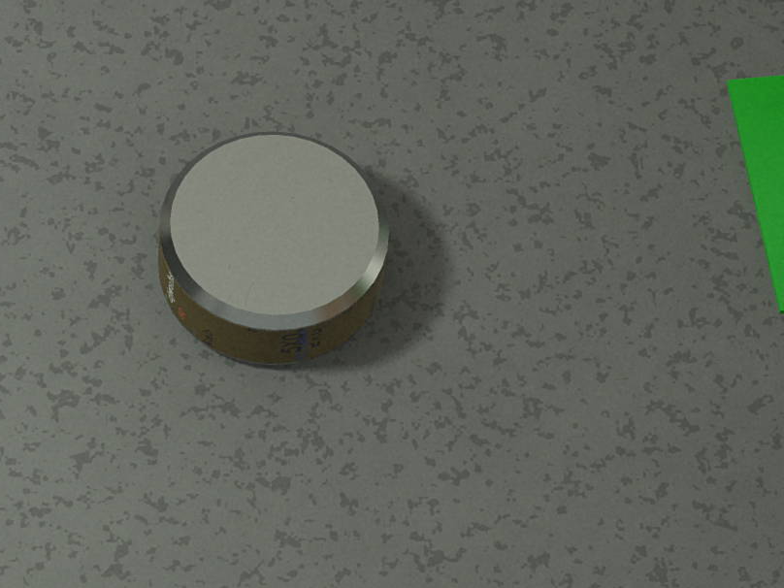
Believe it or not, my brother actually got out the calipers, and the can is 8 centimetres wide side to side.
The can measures 8 centimetres across.
